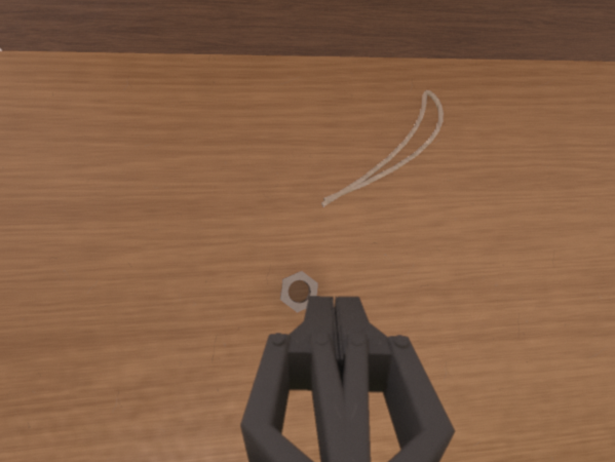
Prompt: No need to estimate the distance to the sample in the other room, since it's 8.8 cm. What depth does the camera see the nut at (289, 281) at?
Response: Around 32.6 cm.

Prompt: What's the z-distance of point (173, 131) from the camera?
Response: Close to 35.5 cm.

